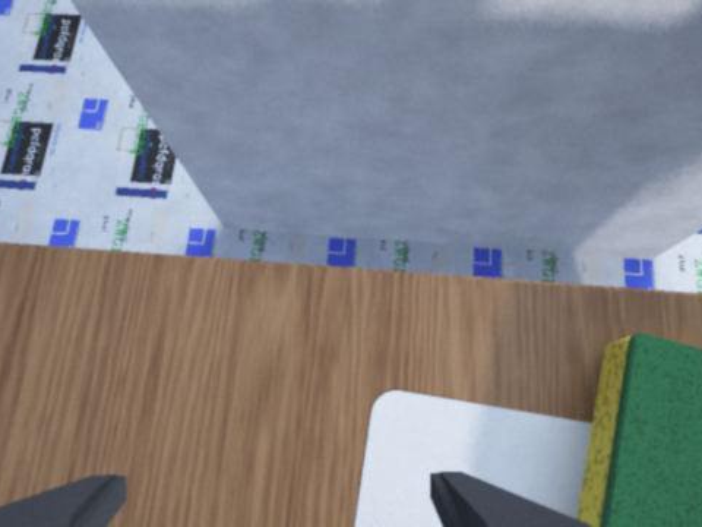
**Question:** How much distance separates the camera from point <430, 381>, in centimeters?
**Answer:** 25.2 centimeters.

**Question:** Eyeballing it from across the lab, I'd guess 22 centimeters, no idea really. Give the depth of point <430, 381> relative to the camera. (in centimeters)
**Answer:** 25.2 centimeters.

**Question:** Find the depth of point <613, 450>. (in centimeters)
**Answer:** 21.6 centimeters.

